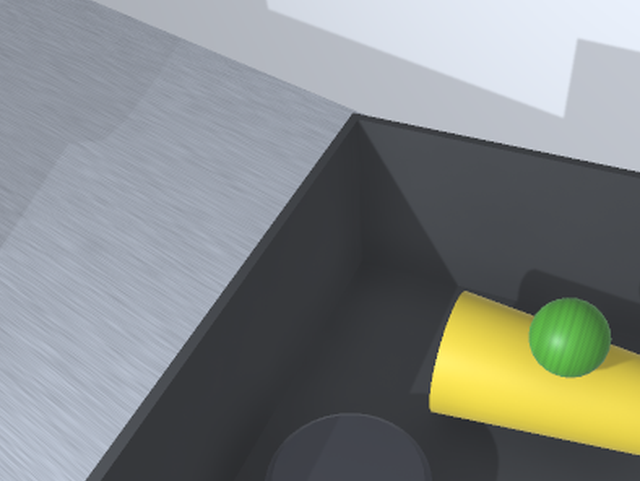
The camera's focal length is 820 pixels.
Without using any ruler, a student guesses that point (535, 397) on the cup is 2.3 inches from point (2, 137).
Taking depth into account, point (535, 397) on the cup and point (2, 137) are 20.3 inches apart.
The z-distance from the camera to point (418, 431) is 18.4 inches.
